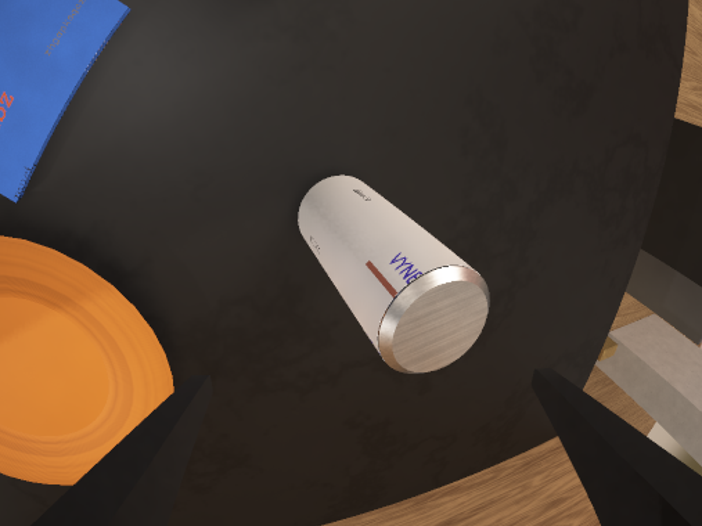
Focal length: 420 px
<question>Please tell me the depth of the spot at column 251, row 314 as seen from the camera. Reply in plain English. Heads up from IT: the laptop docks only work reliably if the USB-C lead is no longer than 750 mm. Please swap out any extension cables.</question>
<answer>Close to 289 mm.</answer>
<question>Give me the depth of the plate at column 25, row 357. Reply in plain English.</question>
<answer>It's about 232 mm away.</answer>
